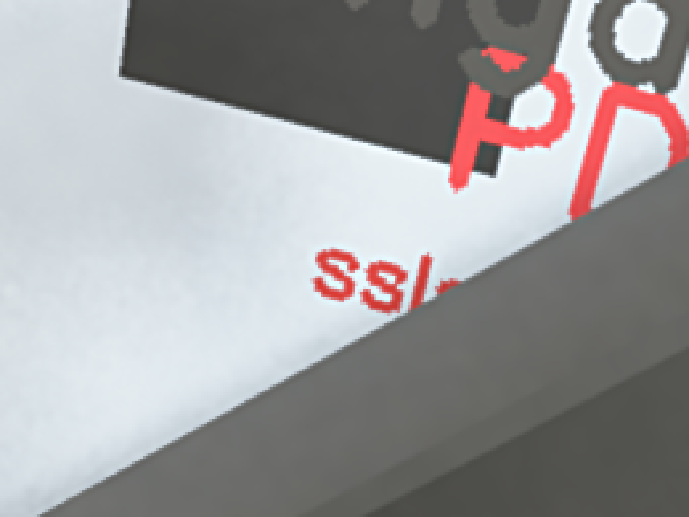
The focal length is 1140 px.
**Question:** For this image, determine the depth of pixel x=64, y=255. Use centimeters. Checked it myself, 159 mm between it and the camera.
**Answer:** 15.9 centimetres

